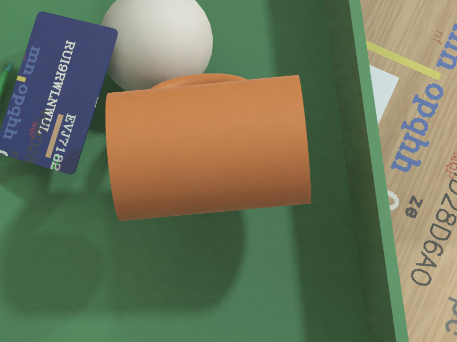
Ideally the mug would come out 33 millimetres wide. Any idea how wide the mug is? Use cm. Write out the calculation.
Distance ≈ 64.8 cm
Endpoints: (107, 152), (306, 134)
Span in pixels = √((306 − 107)² + (152 − 134)²) = 200 px
Focal length ≈ 1300 px
Physical span = distance × span in pixels / focal length = 64.8 × 200 / 1300 = 10.0 cm
